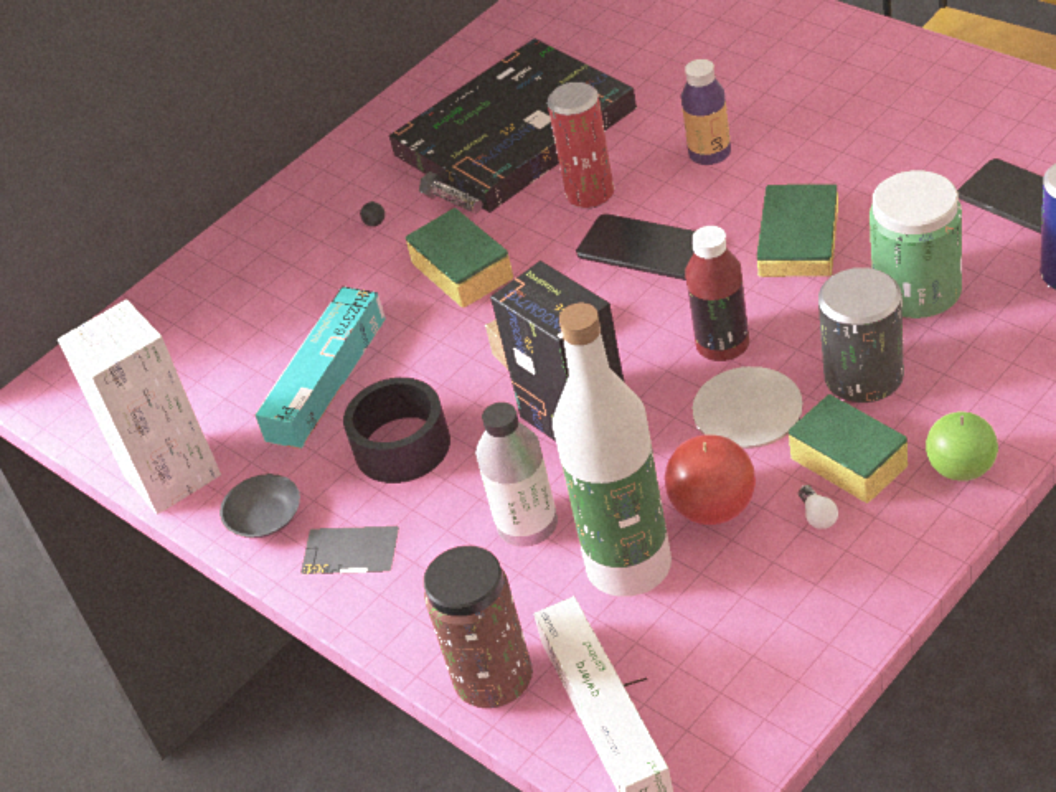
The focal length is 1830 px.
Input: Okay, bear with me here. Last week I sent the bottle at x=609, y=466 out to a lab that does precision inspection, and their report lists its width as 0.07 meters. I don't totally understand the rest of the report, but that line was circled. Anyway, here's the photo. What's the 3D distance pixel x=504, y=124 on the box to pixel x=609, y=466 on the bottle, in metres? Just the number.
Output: 0.65
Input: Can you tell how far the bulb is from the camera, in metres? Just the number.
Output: 1.51
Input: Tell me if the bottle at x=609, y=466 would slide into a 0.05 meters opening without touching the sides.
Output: Nope.
